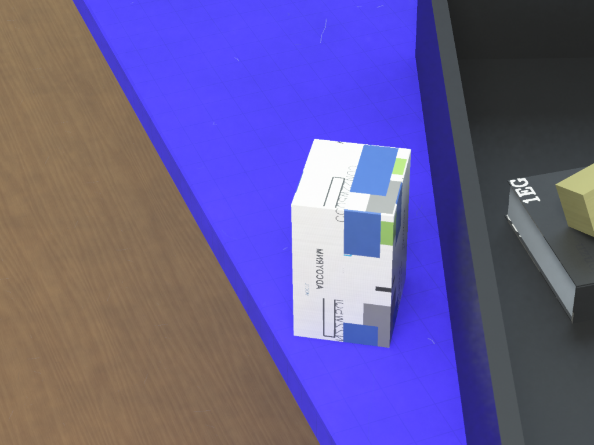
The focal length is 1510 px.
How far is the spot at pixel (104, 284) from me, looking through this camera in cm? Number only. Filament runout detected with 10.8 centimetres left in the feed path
239.8
